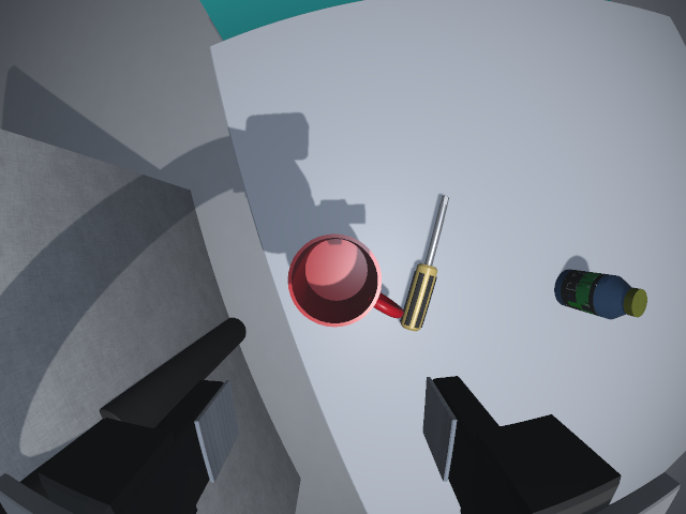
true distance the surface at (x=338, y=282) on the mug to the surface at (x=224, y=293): 75.2 centimetres.
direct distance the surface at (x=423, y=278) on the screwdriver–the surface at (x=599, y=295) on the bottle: 20.6 centimetres.
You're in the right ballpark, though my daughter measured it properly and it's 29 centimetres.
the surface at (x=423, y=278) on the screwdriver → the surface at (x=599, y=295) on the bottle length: 29 centimetres.
